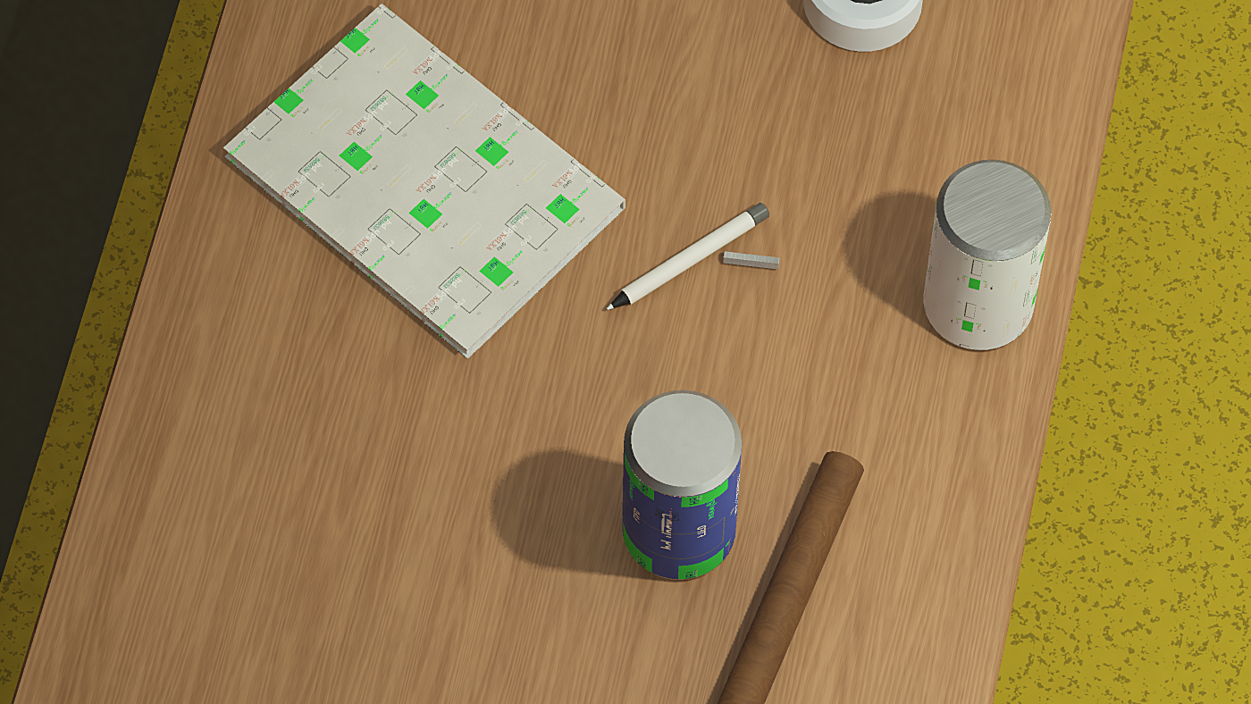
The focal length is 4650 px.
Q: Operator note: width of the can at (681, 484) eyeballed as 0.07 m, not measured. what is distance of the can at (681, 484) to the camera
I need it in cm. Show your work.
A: Physical size ≈ 6.5 cm
Opposite edges: (623, 483), (738, 486)
Size in pixels = √((738 - 623)² + (486 - 483)²) = 115 px
Depth = focal length × physical size / size in pixels = 4650 × 6.5 / 115 = 262.8 cm
